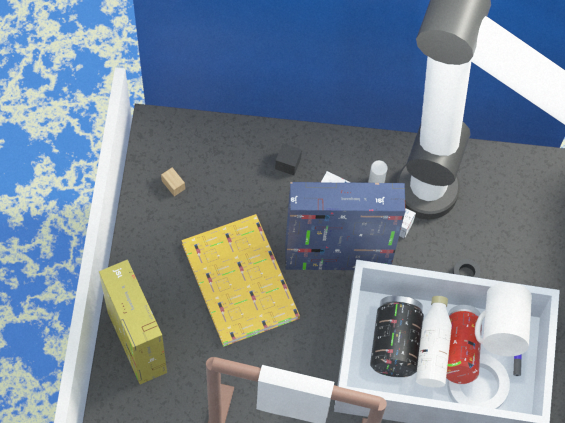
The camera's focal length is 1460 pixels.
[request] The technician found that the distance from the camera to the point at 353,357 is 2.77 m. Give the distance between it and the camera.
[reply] 2.77 m
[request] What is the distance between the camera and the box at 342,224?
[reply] approximately 2.65 m
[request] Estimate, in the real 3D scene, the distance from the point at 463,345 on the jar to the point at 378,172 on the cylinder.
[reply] approximately 0.39 m
